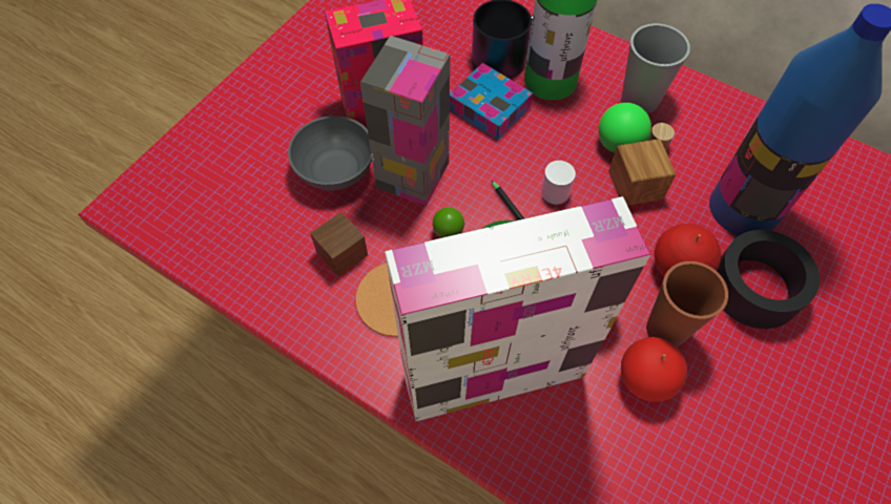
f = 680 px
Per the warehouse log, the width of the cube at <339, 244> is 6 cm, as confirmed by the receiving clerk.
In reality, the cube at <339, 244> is 6 cm wide.
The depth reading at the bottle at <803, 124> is 77 cm.
